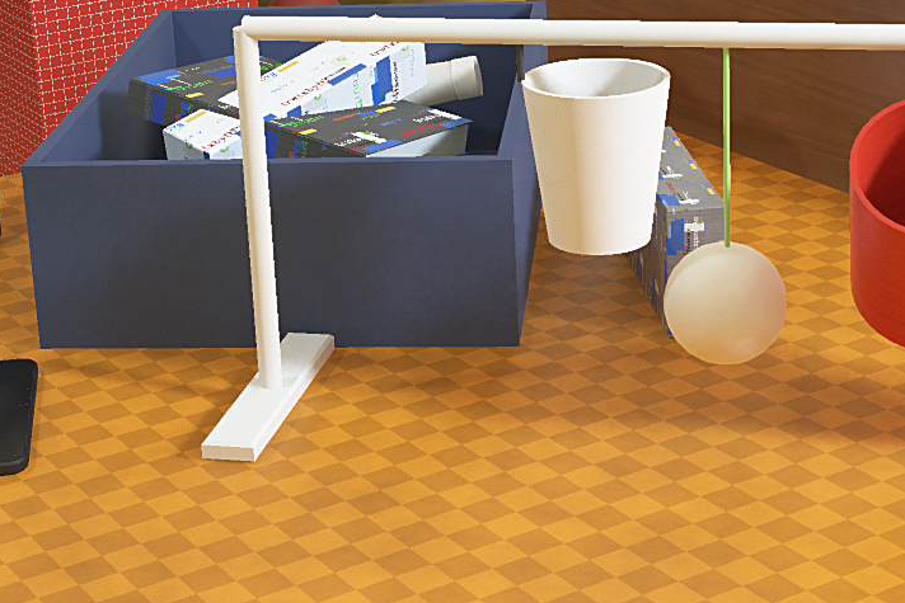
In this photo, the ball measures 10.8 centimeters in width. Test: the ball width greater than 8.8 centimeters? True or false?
true
